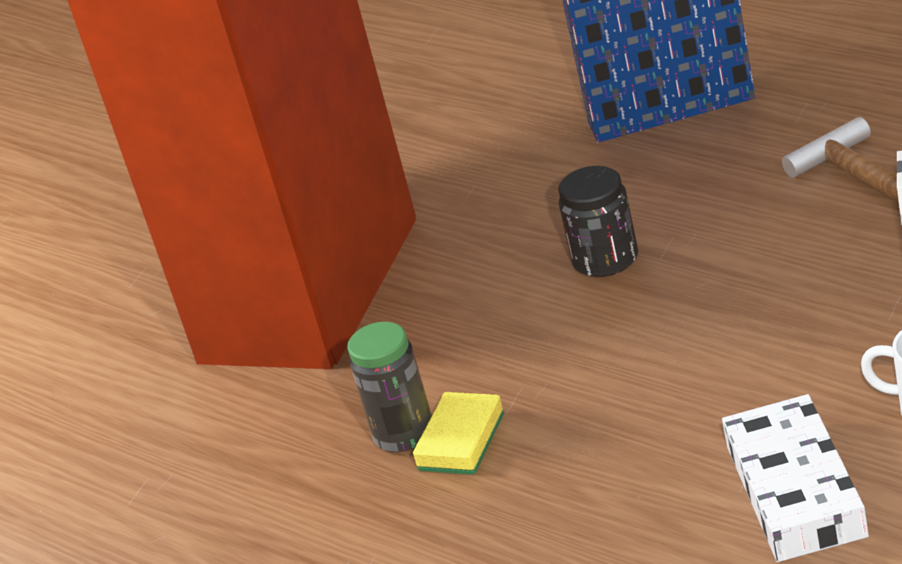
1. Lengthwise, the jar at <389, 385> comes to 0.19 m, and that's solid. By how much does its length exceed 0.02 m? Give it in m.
That comes to 0.17 m.
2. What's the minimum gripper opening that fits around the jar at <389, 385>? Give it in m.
0.09 m
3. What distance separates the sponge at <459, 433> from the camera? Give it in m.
3.21 m.
